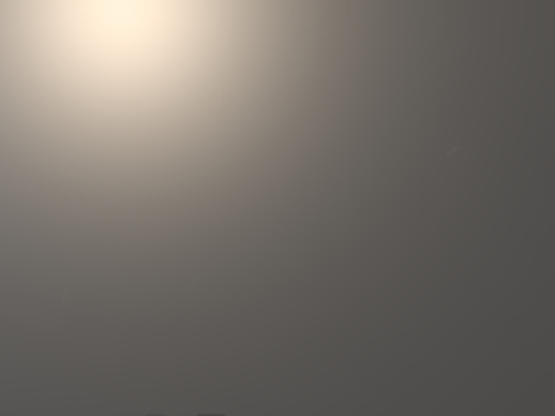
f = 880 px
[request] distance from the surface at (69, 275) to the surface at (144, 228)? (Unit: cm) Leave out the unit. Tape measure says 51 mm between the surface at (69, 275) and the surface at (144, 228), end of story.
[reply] 5.1
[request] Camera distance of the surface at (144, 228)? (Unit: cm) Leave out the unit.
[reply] 48.9
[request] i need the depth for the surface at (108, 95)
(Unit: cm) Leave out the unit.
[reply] 47.4
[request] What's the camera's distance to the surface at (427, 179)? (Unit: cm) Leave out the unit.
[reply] 49.2
